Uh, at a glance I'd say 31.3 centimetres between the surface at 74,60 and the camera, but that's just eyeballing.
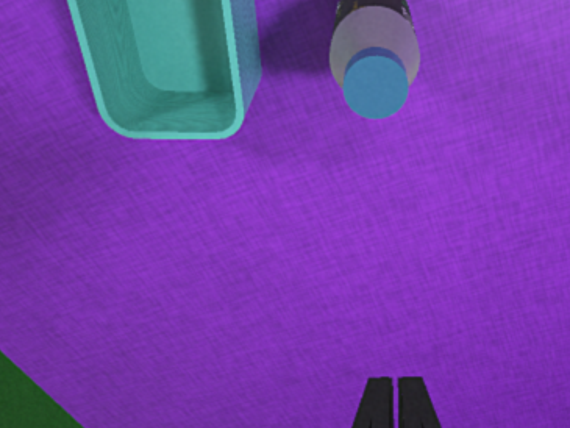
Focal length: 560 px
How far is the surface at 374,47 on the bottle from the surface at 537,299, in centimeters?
approx. 32.6 centimetres
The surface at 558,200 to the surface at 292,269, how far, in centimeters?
approx. 22.7 centimetres
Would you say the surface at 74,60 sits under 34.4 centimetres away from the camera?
no
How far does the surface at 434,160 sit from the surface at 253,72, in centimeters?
approx. 14.8 centimetres
